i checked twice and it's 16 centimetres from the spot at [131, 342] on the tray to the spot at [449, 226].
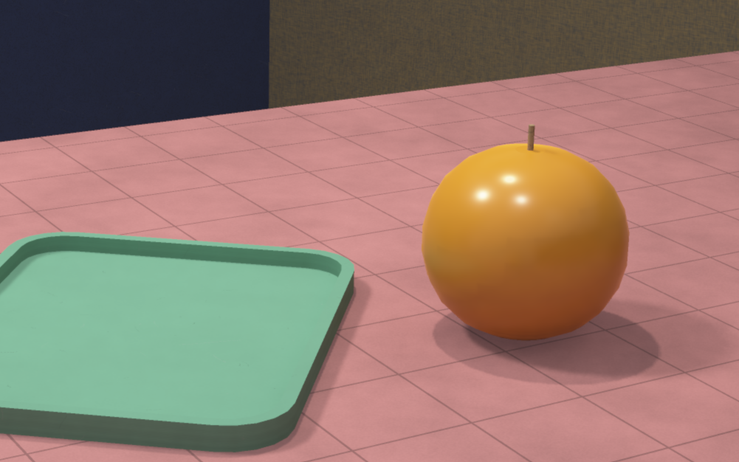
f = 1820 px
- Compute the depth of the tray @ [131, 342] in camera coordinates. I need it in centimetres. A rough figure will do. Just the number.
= 86
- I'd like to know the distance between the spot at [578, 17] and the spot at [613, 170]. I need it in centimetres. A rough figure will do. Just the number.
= 313
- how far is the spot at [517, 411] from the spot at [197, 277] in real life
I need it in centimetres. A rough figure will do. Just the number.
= 22
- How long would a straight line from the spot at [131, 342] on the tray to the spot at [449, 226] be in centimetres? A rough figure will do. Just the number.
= 16
